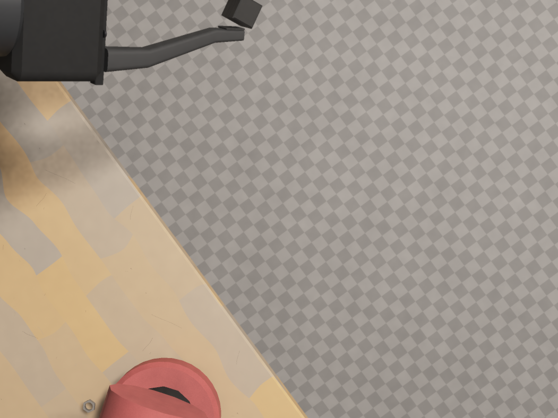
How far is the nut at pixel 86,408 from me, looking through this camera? 1028 millimetres.
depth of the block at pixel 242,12 816 millimetres.
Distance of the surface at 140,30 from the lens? 1855 millimetres.
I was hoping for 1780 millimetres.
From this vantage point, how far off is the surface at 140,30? 1855 millimetres.
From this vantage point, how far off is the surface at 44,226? 1031 millimetres.
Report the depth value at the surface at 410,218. 1853 millimetres.
